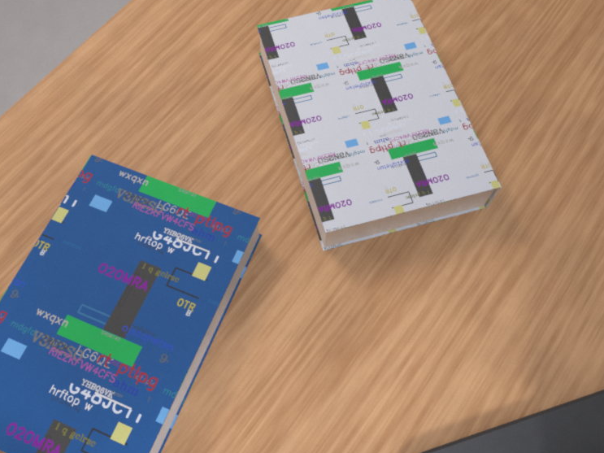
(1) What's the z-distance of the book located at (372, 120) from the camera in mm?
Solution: 440 mm
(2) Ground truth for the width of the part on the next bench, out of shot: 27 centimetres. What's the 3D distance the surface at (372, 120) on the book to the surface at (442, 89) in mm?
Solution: 61 mm
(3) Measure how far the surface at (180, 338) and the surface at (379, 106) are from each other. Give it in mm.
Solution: 220 mm
